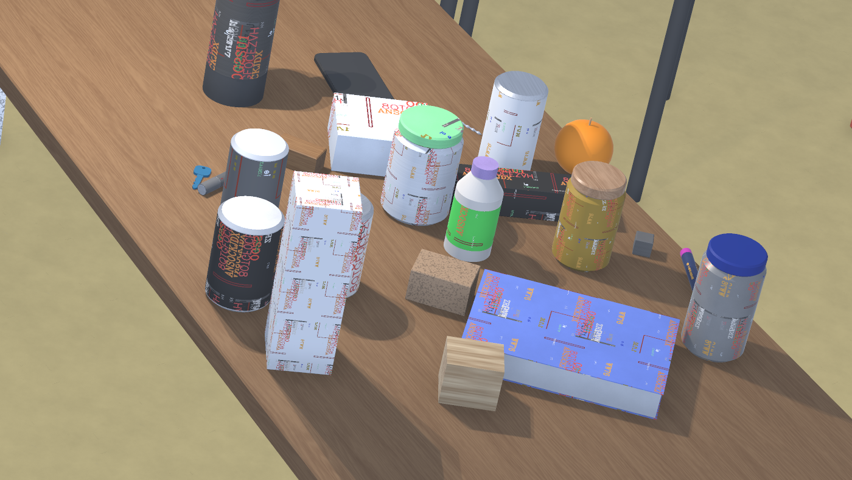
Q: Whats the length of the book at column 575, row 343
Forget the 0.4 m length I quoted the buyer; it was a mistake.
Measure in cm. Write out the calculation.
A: Depth: about 324.2 cm
Opposite edges: (468, 317), (668, 369)
Apparent size = sqrt((668 - 468)^2 + (369 - 317)^2) = 207 px
Focal length: about 2940 px
Physical size = depth * apparent size / focal length = 324.2 * 207 / 2940 = 22.8 cm
